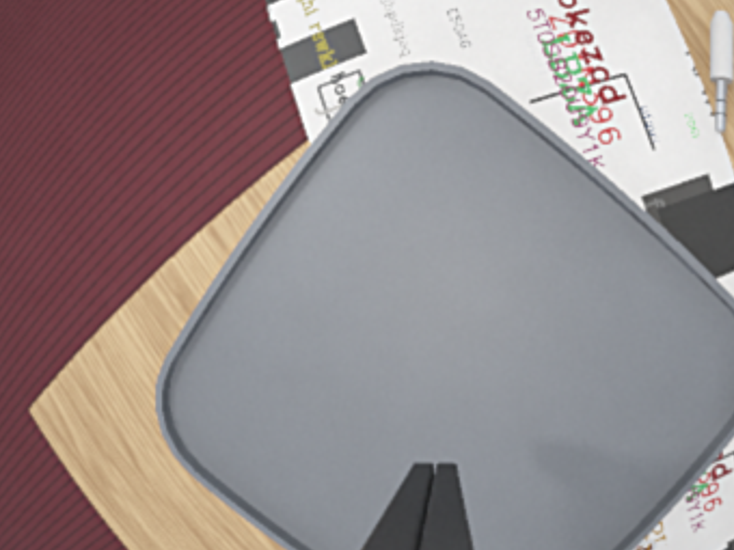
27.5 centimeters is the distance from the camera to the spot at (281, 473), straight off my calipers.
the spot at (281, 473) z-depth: 27.5 centimeters
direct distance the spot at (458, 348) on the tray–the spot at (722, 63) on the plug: 20.7 centimeters
